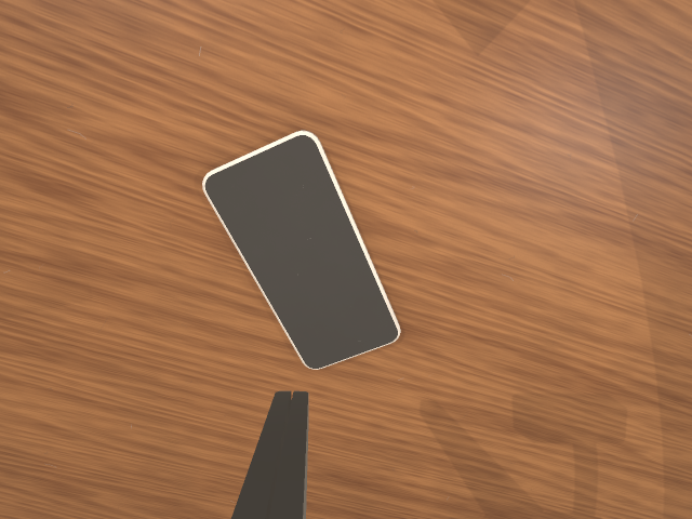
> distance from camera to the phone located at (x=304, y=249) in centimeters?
Around 23 centimetres.
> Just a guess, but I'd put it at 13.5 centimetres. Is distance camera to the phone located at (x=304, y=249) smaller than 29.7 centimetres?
Yes.
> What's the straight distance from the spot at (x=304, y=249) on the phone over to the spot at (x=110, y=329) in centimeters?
Around 14.9 centimetres.
